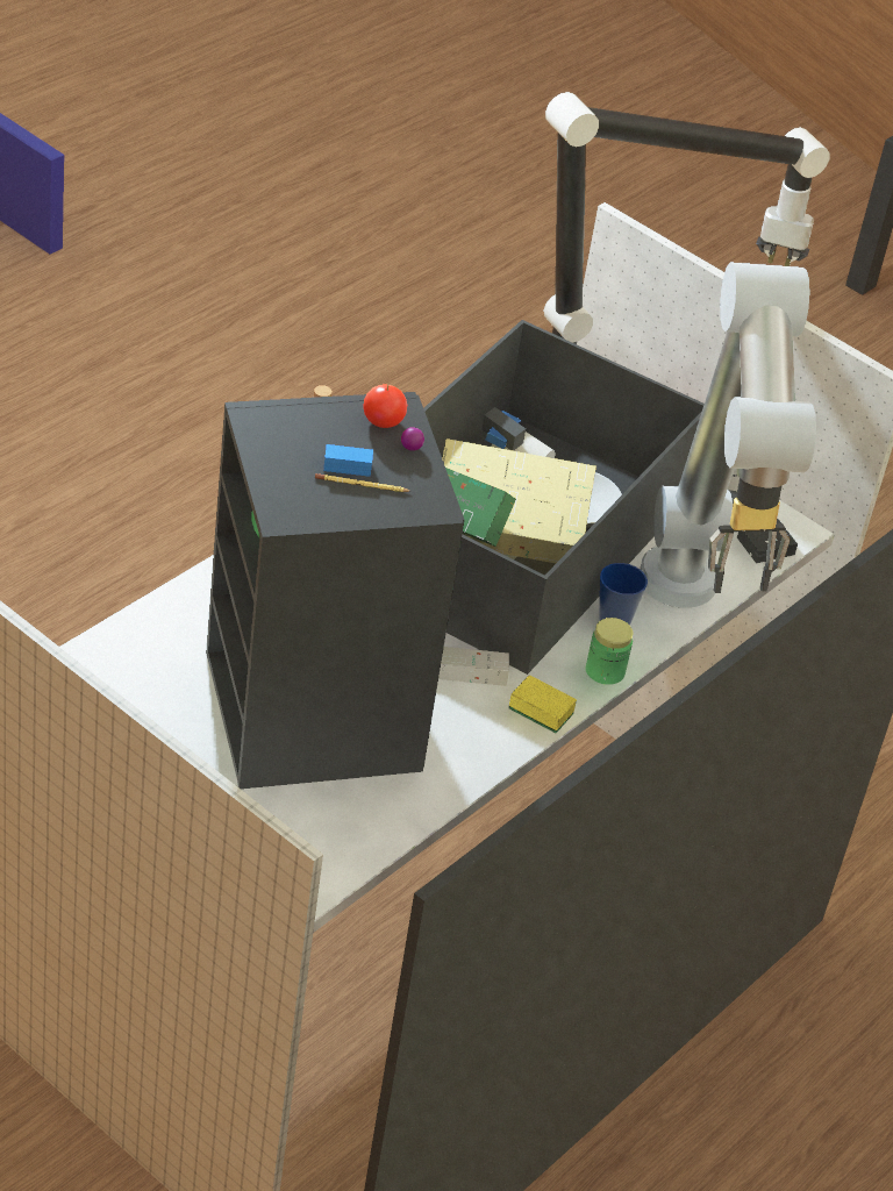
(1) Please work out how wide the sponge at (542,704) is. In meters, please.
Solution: roughly 0.07m
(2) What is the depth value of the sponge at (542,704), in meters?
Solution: roughly 4.15m
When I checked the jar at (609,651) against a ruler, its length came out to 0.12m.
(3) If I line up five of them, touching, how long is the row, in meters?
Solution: 0.6m
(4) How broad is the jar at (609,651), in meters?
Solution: roughly 0.07m
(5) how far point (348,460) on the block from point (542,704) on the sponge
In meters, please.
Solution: roughly 0.68m
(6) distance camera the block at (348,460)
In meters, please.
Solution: roughly 3.92m
